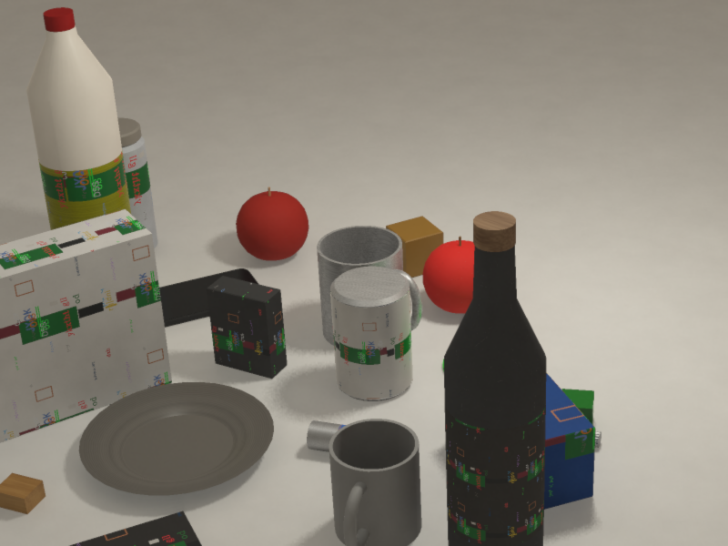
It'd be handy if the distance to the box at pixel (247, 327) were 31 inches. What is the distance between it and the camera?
I'd say 53.3 inches.
